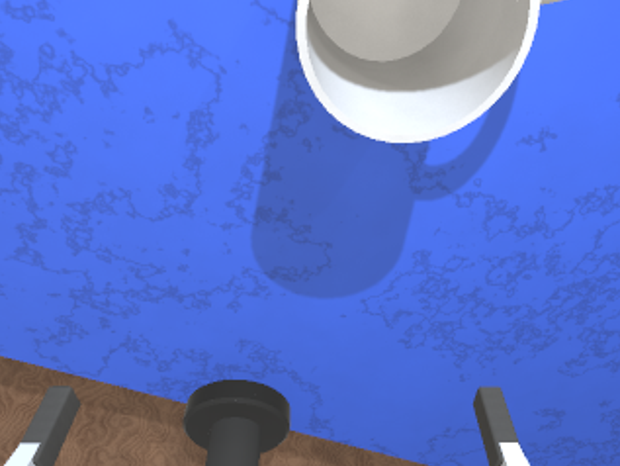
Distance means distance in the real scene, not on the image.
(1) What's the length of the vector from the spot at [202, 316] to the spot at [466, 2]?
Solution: about 25.2 cm
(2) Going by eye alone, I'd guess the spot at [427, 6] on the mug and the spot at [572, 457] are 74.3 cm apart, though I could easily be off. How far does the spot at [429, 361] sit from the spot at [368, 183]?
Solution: about 17.4 cm
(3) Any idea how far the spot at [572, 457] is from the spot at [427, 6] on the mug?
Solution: about 46.8 cm
